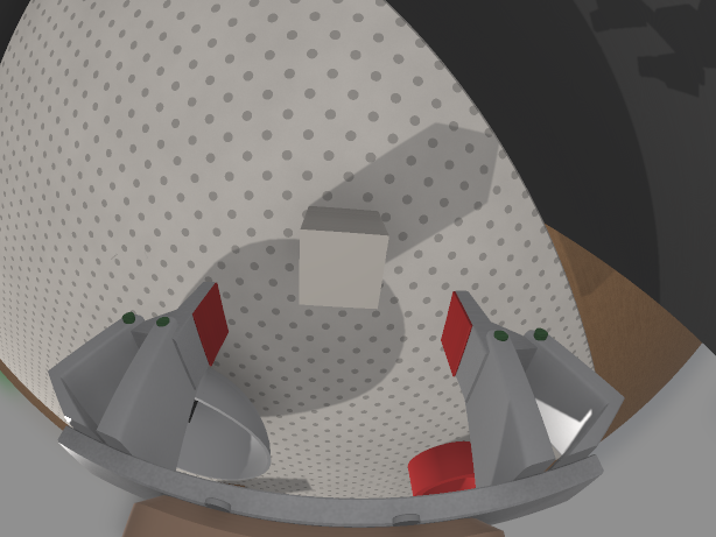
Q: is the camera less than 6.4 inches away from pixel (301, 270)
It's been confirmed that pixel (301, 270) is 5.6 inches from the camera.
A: Yes.
